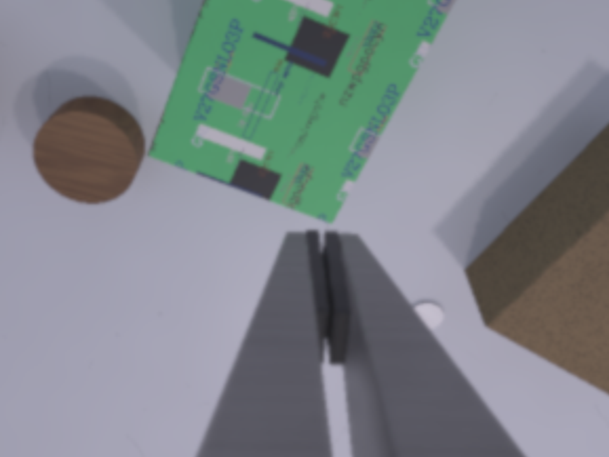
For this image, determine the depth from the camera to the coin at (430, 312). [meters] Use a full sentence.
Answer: Seen from the camera, the coin at (430, 312) lies at a depth of 0.391m.
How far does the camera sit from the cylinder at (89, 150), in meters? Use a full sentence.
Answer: The camera is separated from the cylinder at (89, 150) by 0.305m.
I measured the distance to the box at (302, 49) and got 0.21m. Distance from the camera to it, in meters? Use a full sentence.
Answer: Along the camera's viewing axis, the box at (302, 49) is 0.21m out.
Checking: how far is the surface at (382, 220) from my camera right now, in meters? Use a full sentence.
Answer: Seen from the camera, the surface at (382, 220) lies at a depth of 0.349m.
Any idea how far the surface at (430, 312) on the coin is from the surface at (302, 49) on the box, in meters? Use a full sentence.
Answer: Taking depth into account, the surface at (430, 312) on the coin and the surface at (302, 49) on the box are 0.219m apart.
